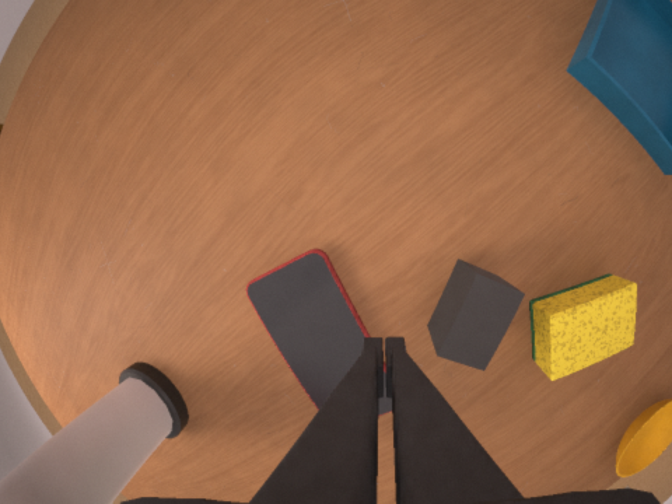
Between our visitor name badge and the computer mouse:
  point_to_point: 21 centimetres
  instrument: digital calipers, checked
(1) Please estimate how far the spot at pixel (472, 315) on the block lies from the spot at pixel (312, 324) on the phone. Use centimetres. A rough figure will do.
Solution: ~11 centimetres.
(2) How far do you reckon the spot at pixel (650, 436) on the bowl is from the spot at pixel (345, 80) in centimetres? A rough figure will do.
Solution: ~53 centimetres.
